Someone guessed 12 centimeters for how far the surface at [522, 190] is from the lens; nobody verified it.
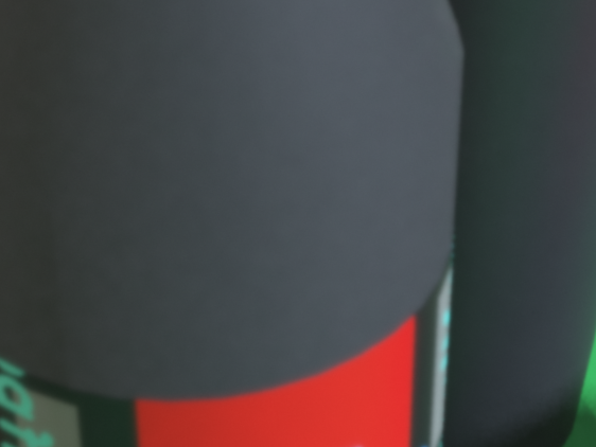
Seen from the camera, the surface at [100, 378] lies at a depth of 19.6 centimeters.
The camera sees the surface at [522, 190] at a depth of 29.6 centimeters.
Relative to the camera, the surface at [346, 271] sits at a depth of 19.3 centimeters.
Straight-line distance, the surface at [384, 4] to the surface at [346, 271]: 2.7 centimeters.
